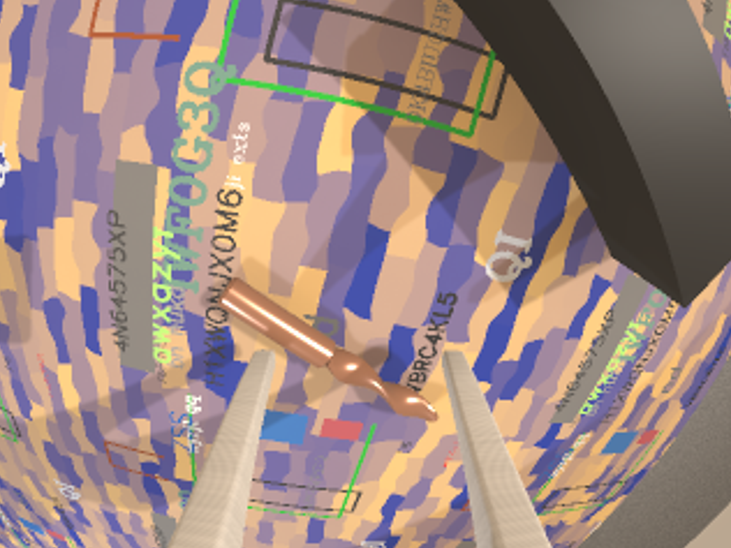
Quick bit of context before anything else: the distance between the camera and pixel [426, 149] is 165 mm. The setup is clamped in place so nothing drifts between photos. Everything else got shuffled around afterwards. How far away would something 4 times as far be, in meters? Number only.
0.66
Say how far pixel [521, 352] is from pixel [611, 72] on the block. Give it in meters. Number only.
0.16
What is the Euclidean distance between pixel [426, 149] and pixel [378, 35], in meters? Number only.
0.053
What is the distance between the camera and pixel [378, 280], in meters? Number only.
0.188
